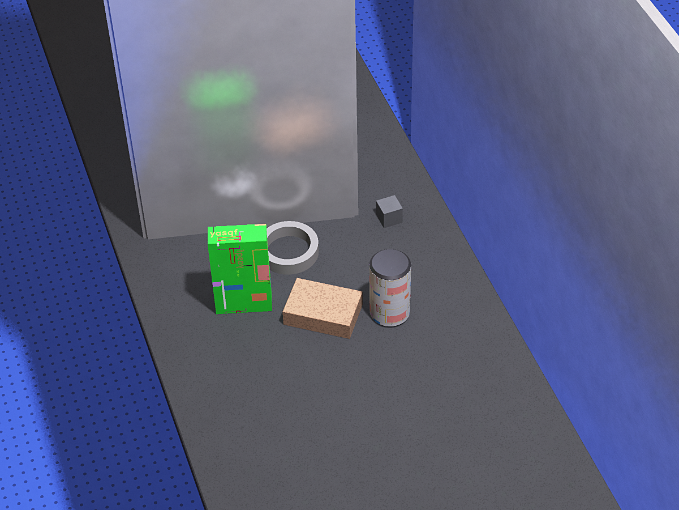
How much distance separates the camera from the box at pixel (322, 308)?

2.44 m

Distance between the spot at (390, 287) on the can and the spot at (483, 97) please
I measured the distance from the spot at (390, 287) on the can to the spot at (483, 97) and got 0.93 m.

0.93 m

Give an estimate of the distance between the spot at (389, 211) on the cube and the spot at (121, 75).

0.53 m

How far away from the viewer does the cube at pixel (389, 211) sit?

2.57 m

